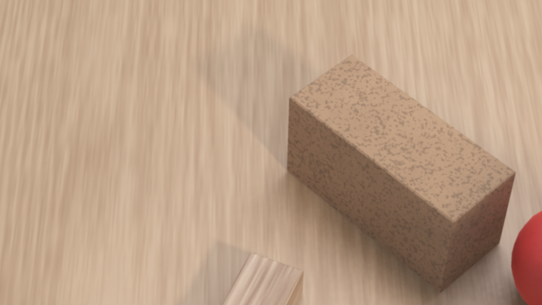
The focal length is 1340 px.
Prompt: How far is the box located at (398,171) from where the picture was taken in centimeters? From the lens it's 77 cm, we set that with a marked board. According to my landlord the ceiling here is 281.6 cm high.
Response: 77

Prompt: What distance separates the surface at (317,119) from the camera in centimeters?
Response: 79.8

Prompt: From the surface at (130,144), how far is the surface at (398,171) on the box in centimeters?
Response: 19.6

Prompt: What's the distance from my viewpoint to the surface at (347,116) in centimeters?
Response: 79.8

